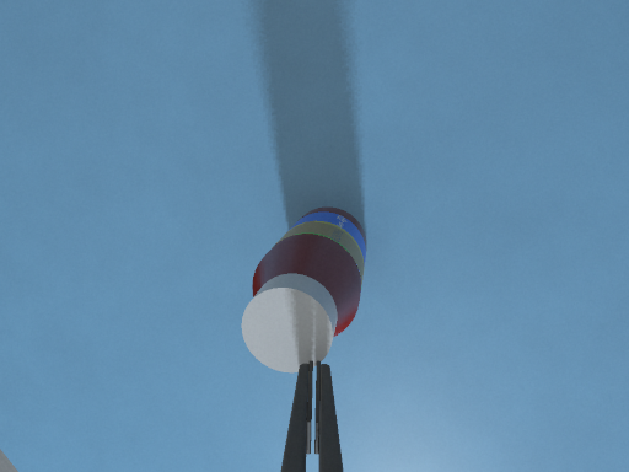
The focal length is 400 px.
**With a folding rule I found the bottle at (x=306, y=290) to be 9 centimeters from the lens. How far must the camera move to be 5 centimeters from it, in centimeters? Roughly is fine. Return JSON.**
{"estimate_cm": 4}

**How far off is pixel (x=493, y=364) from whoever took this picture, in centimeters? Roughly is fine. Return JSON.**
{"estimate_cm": 16}

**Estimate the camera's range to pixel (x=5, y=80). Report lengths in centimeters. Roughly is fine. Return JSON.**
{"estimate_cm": 17}

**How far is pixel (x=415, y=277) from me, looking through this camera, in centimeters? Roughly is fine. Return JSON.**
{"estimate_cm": 16}

